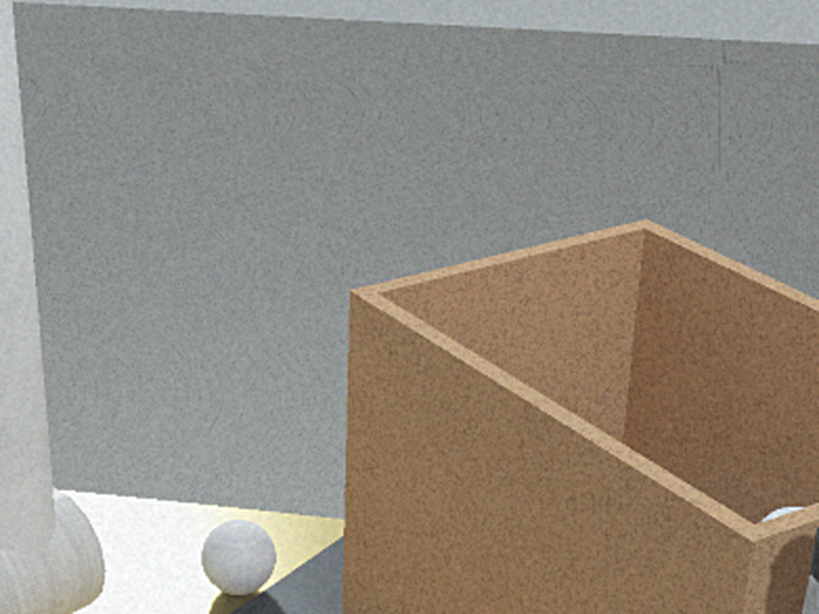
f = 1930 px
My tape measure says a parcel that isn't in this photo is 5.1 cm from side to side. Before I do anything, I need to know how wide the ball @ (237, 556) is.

4.3 cm

